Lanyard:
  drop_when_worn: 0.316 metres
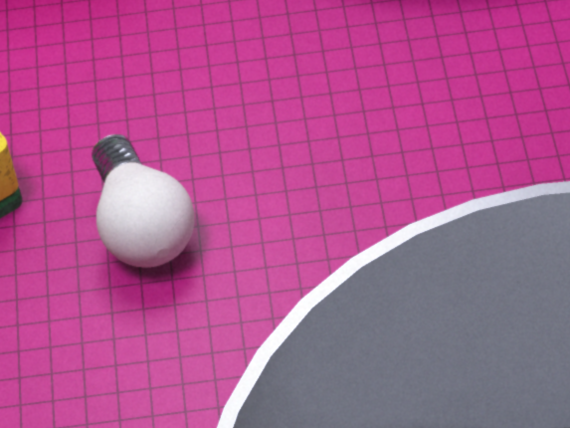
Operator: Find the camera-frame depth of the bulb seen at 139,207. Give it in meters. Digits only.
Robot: 0.484
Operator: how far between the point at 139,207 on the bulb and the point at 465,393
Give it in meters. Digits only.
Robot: 0.103
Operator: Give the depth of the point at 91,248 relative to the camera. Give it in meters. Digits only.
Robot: 0.509
